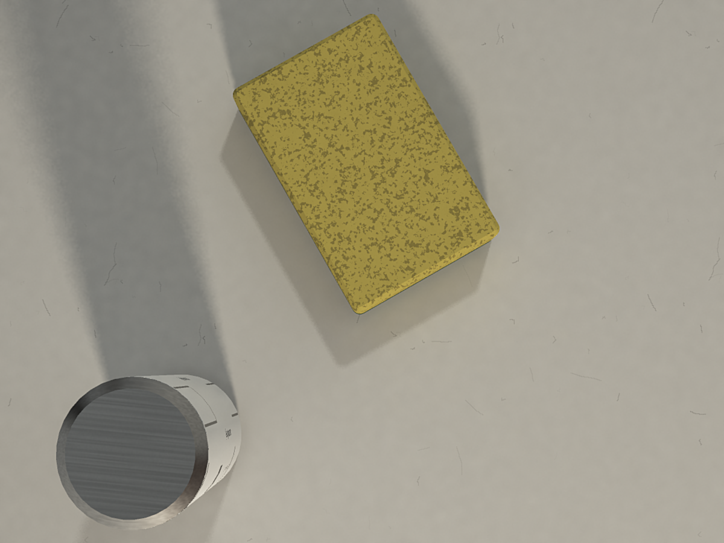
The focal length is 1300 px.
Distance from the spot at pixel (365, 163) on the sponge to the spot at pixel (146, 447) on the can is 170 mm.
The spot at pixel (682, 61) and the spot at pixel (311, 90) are 170 mm apart.
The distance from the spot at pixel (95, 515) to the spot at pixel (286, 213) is 185 mm.
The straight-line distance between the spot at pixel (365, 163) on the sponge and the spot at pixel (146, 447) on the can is 170 mm.
